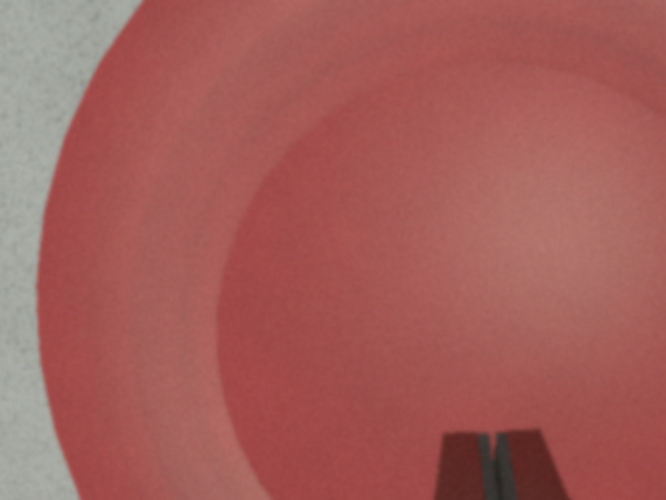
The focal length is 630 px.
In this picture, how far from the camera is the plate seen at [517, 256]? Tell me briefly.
Close to 0.134 meters.
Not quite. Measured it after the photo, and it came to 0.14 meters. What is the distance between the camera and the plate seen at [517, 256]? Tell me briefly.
The depth is 0.14 meters.
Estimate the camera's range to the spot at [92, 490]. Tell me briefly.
It's 0.173 meters away.
